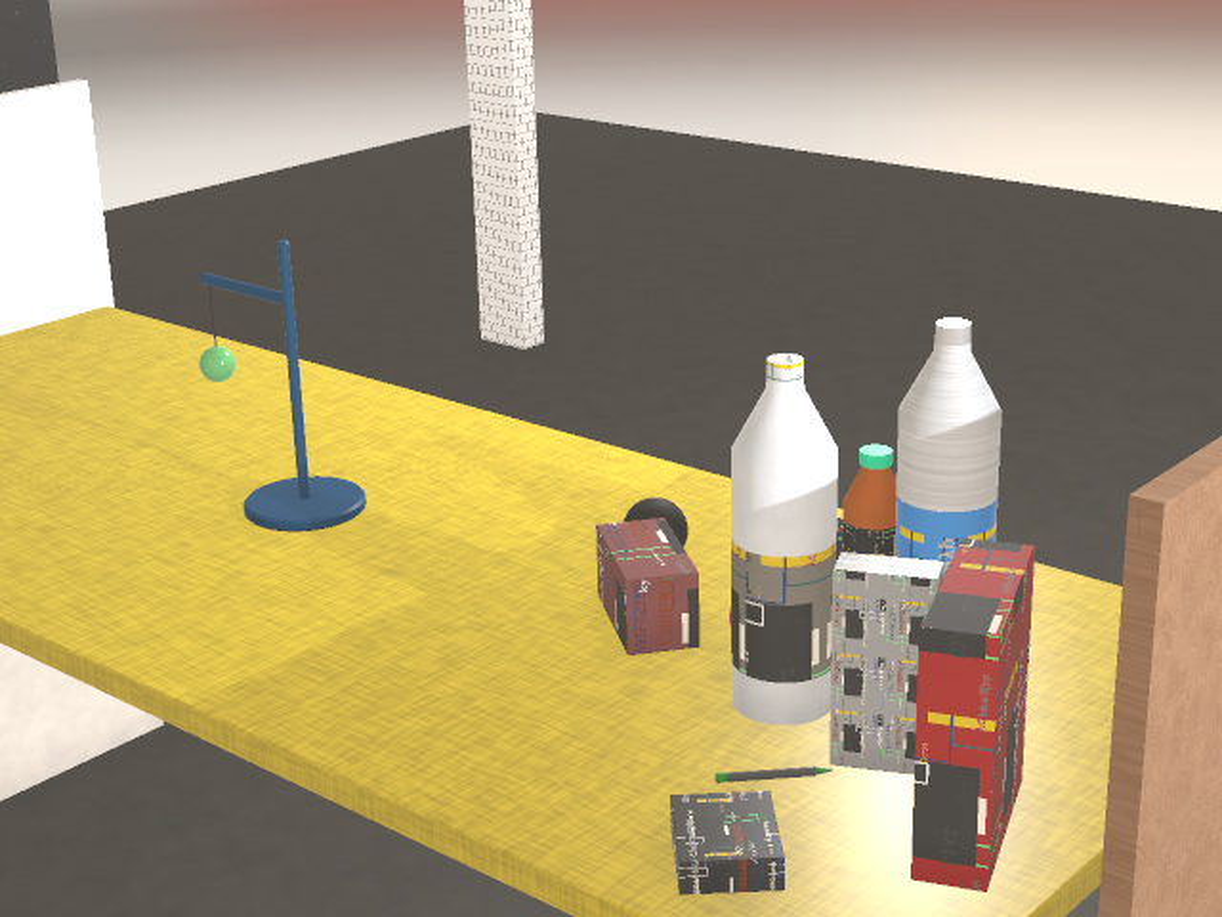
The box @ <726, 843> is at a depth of 1.45 m.
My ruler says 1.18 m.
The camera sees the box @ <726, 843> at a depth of 1.18 m.
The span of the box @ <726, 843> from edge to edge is 0.06 m.
